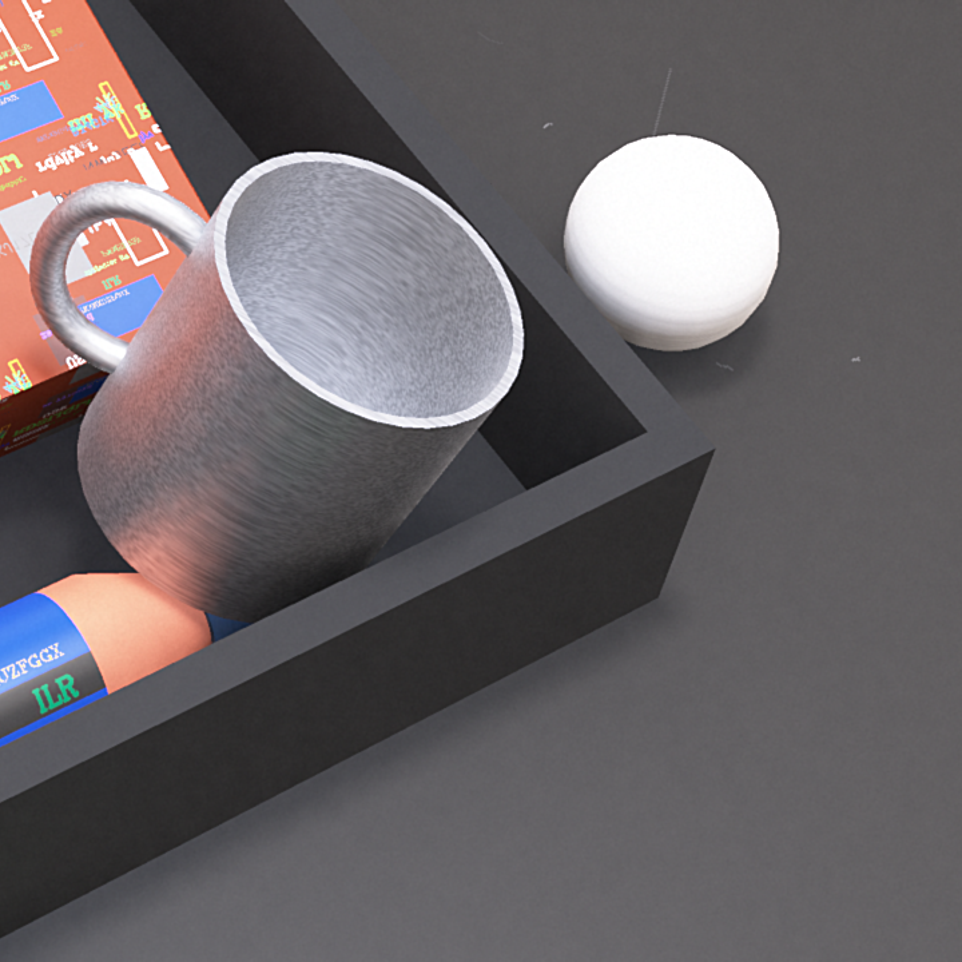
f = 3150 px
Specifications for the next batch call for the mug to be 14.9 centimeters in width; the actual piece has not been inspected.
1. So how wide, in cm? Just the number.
12.7
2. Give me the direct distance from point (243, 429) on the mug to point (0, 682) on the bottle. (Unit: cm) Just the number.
9.5
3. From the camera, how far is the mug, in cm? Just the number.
80.7
